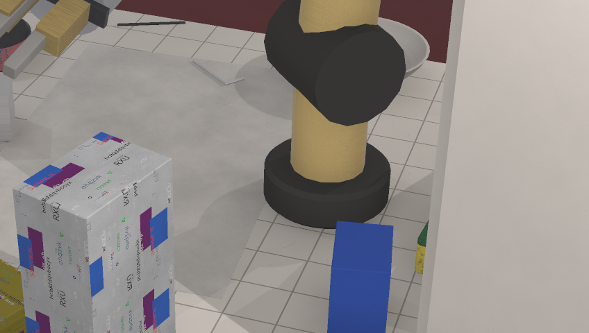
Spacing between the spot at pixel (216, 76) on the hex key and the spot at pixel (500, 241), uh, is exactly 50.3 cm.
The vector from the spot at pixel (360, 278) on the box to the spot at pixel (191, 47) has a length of 42.5 cm.
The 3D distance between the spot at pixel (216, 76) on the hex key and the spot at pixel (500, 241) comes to 50.3 cm.
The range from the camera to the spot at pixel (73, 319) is 70.5 cm.
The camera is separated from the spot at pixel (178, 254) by 86.9 cm.
